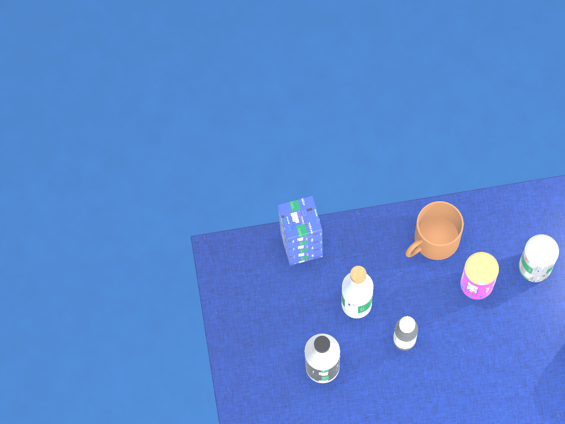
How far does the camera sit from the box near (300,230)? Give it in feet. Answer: approximately 10.7 feet
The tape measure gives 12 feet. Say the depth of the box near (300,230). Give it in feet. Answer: 12 feet
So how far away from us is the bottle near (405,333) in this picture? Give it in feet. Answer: approximately 12.1 feet
